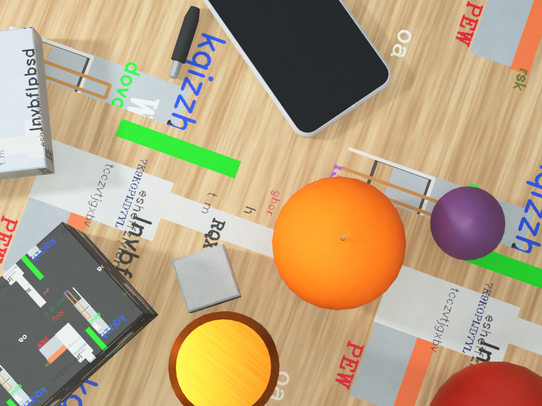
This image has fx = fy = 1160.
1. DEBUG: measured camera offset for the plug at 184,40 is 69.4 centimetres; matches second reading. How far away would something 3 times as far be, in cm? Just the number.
208.2
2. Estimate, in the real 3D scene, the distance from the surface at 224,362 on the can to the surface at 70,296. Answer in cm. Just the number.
10.7
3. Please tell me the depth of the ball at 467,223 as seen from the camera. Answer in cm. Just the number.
64.9
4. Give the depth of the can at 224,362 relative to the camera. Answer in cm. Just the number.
54.9
